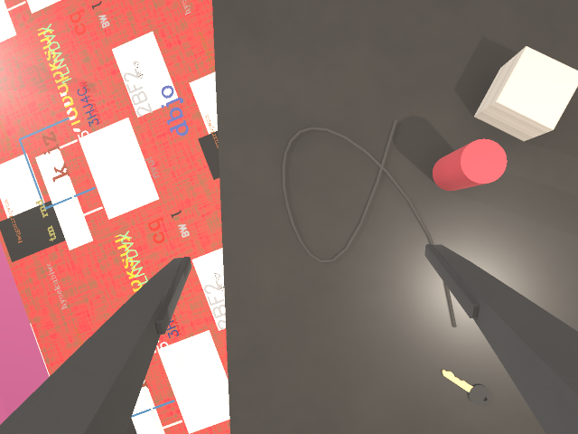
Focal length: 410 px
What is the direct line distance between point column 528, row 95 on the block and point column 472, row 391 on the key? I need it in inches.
11 inches.

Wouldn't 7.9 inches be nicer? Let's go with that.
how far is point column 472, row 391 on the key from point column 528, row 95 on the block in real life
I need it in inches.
11 inches.

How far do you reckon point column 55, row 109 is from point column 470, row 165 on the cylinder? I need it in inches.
16.6 inches.

